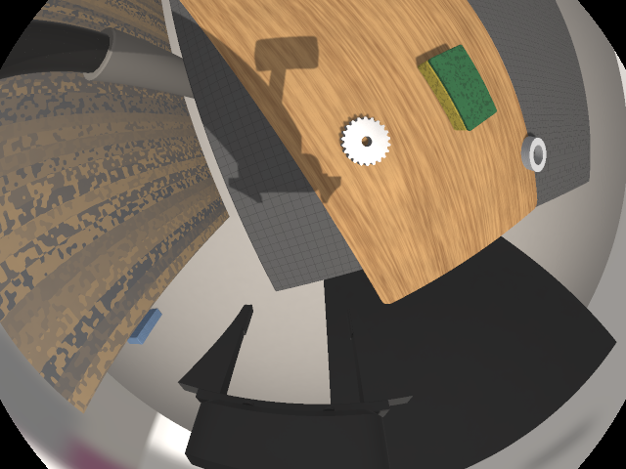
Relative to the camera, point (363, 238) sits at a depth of 27.3 cm.
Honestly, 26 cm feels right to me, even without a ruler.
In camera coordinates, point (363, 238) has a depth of 27.3 cm.
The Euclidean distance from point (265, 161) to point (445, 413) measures 56.8 cm.
